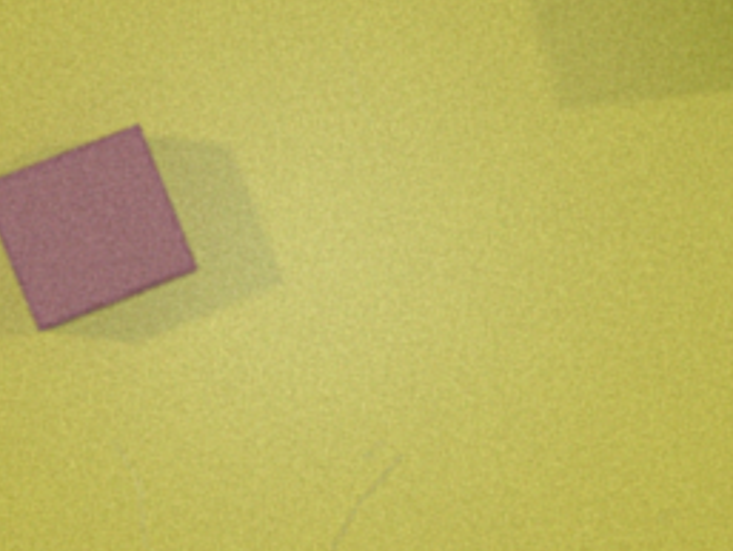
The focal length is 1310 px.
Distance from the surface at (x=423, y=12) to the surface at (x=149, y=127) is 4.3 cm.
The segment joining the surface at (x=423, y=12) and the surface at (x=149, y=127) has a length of 4.3 cm.
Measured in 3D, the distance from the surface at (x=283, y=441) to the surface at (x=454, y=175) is 4.6 cm.
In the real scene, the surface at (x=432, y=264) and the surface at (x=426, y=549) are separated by 4.2 cm, point to point.
